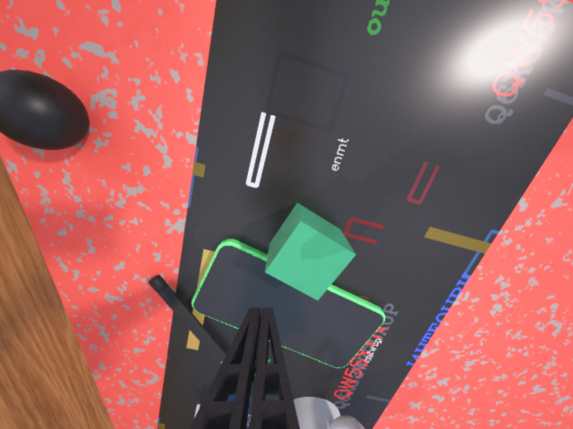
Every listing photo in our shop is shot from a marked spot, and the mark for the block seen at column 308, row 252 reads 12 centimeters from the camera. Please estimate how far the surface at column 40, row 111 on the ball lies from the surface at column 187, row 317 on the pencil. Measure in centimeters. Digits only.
15.5
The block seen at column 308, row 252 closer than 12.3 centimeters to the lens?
yes
